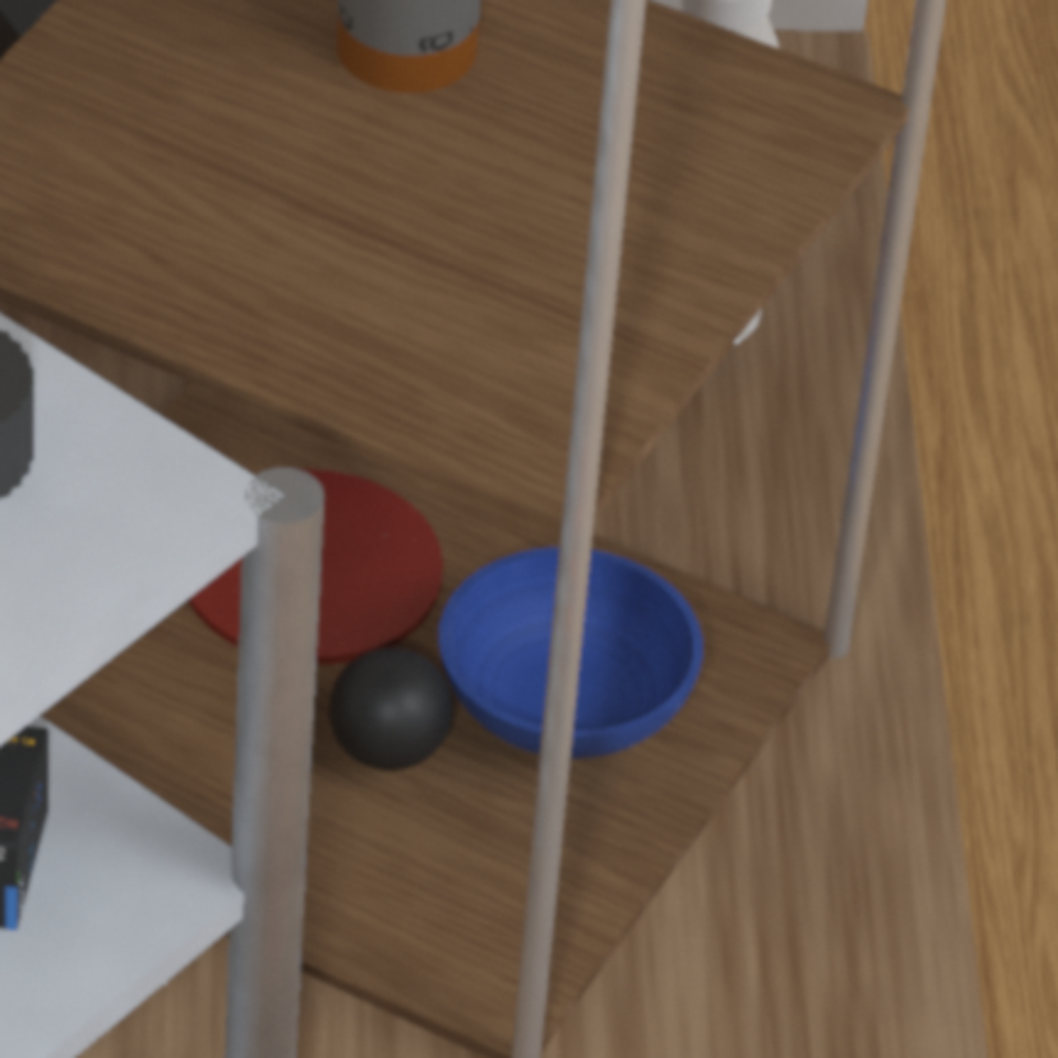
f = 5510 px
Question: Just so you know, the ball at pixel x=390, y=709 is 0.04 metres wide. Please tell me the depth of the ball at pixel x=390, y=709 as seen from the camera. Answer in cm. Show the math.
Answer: True size = 4.0 cm, as given
Endpoints: (346, 753), (433, 666)
Size in pixels = √((433 − 346)² + (753 − 666)²) = 123 px
Depth = focal length × true size ÷ size in pixels = 5510 × 4.0 ÷ 123 = 179.2 cm
